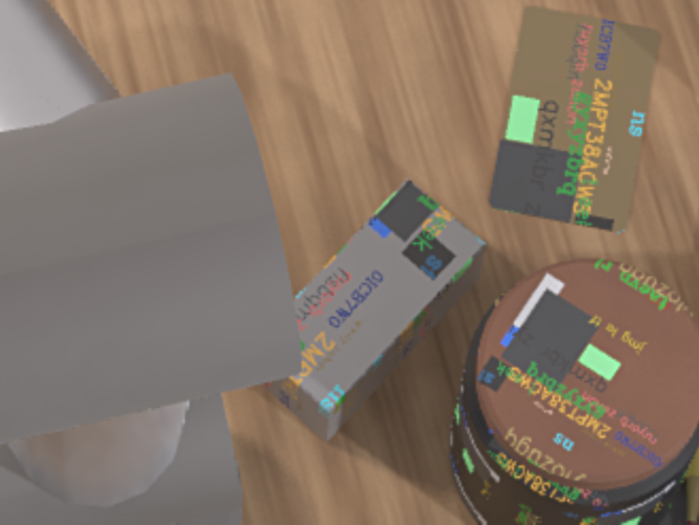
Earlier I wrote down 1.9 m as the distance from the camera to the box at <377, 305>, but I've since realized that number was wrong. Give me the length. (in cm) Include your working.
Depth ≈ 143.5 cm
Edges: (280, 402), (452, 217)
Size in pixels = sqrt((452 - 280)^2 + (402 - 217)^2) = 253 px
Focal length ≈ 3810 px
Physical size = depth * size in pixels / focal length = 143.5 * 253 / 3810 = 9.5 cm
